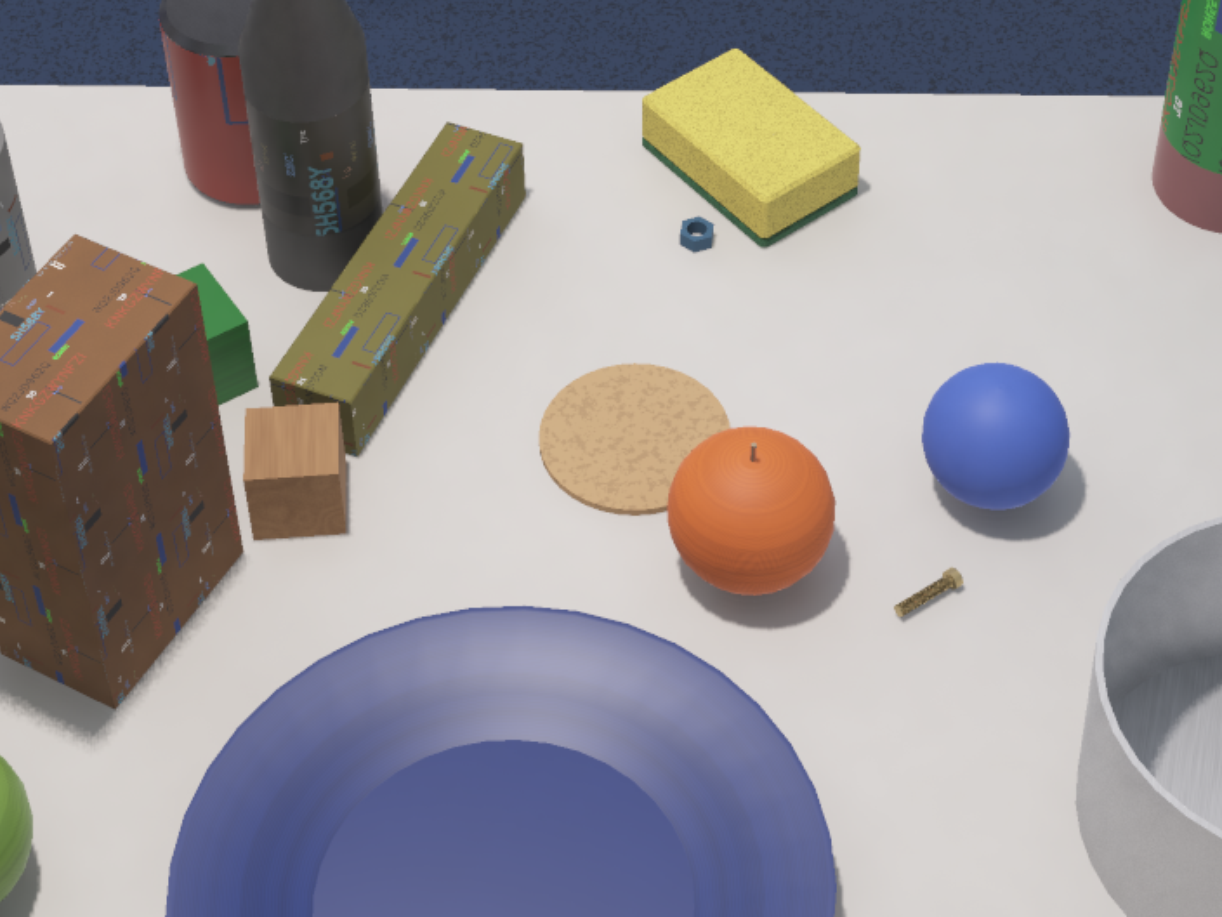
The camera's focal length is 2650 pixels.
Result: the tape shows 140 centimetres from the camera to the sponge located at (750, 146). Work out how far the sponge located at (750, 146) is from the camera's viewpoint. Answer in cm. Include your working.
Distance from the camera = 140.0 cm (as stated)
No estimate is needed, so the answer is 140.0 cm.
